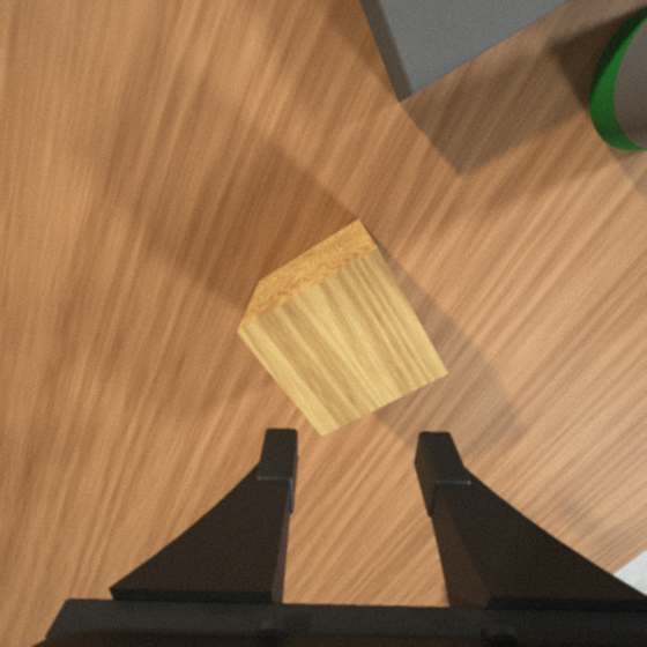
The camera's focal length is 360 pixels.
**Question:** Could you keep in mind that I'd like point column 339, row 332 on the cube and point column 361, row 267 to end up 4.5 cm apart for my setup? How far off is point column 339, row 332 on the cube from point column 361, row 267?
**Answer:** 2.6 cm.

